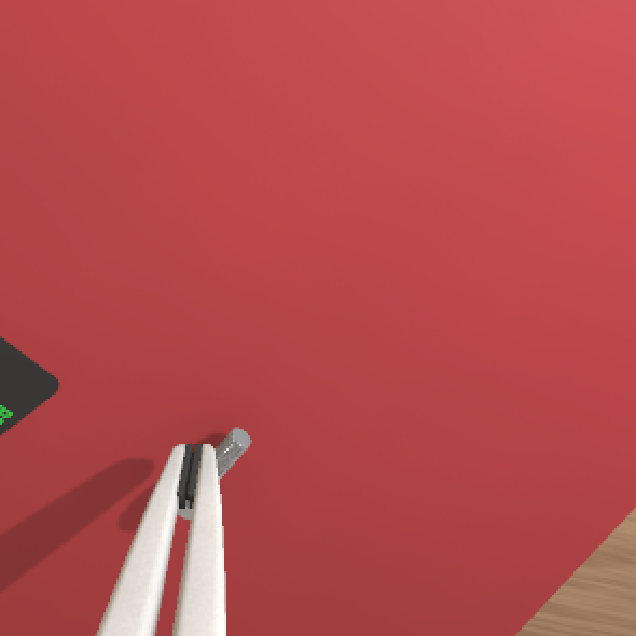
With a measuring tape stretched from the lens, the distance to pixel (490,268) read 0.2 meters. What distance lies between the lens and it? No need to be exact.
0.2 meters, as you mentioned.

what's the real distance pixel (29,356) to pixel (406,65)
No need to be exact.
Straight line: 0.15 meters.

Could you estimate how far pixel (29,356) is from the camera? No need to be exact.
That's 0.2 meters.

